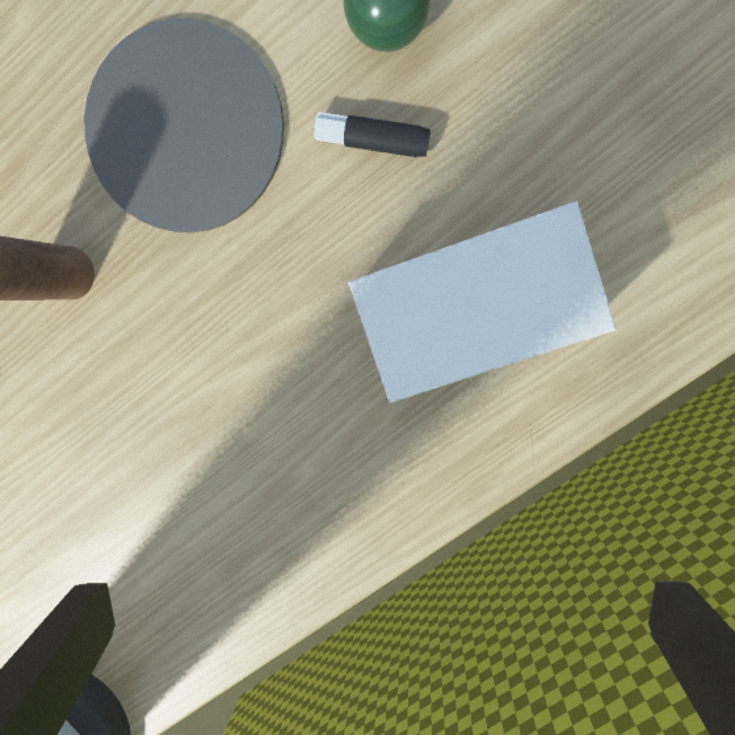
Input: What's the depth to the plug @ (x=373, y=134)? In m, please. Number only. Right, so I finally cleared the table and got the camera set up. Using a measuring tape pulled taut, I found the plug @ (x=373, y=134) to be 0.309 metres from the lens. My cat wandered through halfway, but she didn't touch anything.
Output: 0.309
